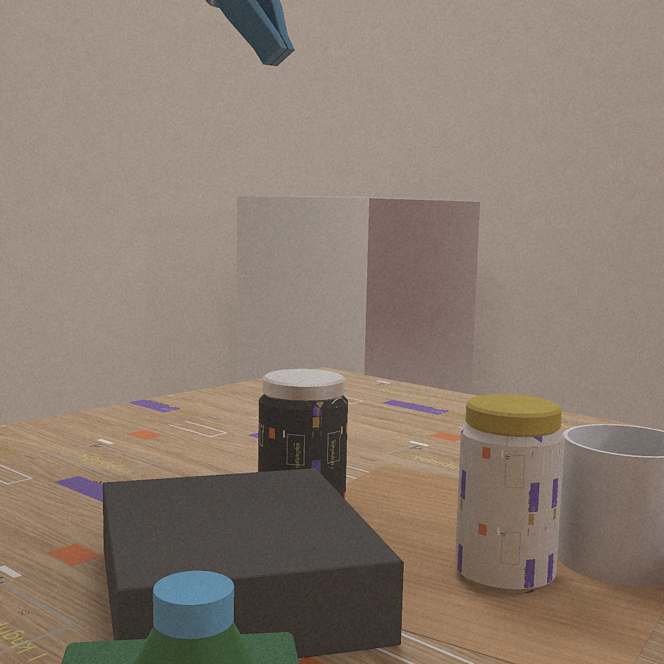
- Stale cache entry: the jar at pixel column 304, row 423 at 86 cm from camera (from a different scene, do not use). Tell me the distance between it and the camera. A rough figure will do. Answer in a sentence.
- Its depth is about 69 cm.
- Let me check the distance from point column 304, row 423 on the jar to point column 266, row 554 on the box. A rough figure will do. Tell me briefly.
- About 20 cm, straight-line.
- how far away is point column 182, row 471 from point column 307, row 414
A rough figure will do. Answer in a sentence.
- They're about 18 cm apart.
